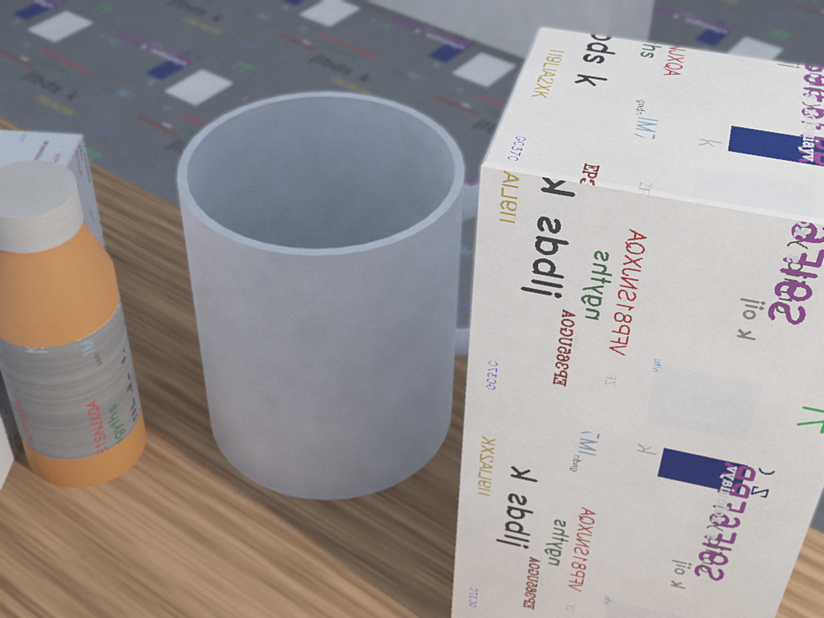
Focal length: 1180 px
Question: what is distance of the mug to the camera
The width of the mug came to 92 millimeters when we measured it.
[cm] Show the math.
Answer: Actual span = 9.2 cm, as given
Edge pixels: (196, 313), (458, 277)
Span in the image = √((458 - 196)² + (313 - 277)²) = 264 px
Depth = focal length × actual span / span in the image = 1180 × 9.2 / 264 = 41.1 cm
